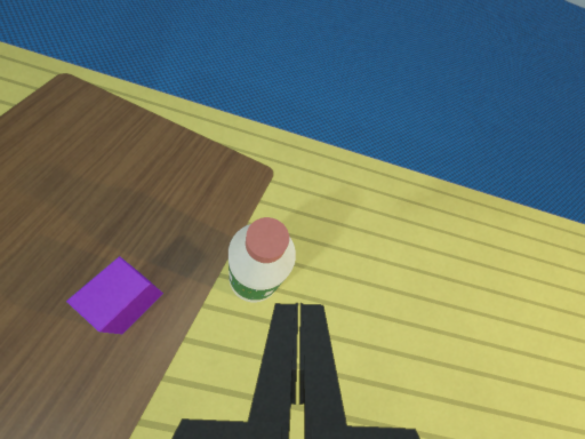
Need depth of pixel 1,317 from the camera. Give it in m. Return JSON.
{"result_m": 0.229}

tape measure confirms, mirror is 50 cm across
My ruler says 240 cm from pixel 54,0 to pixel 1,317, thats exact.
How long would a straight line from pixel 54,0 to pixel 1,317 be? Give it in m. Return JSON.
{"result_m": 2.4}

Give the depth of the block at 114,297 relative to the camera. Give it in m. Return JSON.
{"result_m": 0.227}

